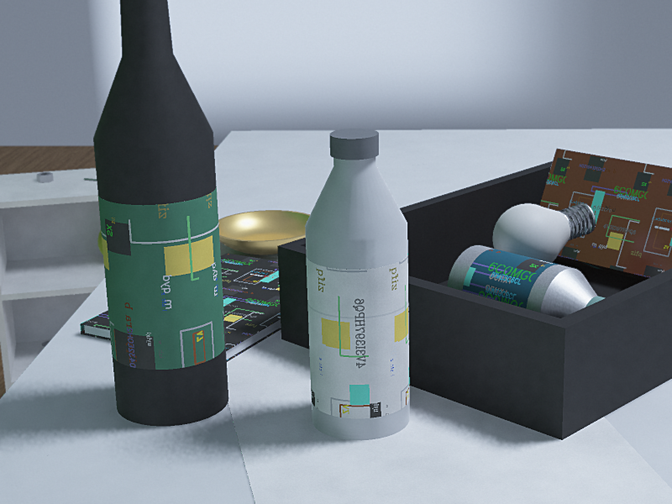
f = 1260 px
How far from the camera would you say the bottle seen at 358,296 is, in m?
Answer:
The camera is 0.768 m from the bottle seen at 358,296.
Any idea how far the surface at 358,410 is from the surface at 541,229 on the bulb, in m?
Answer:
Roughly 0.255 m.
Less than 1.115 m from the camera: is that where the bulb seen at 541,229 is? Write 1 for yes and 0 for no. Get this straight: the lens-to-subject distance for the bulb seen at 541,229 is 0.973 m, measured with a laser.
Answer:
1
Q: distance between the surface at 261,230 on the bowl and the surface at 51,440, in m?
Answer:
I get 0.454 m.
